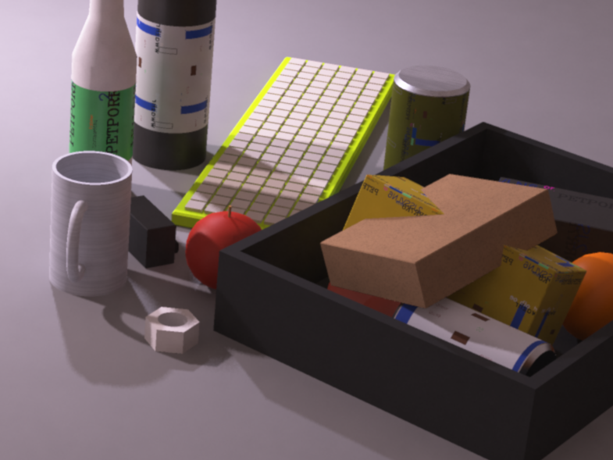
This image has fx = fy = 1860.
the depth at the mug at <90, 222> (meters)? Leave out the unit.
1.56
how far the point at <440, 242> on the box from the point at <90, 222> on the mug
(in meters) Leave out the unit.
0.3
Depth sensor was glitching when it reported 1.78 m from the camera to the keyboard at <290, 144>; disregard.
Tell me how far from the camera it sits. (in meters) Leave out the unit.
1.88
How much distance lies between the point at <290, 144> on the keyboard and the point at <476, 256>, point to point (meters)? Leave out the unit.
0.45
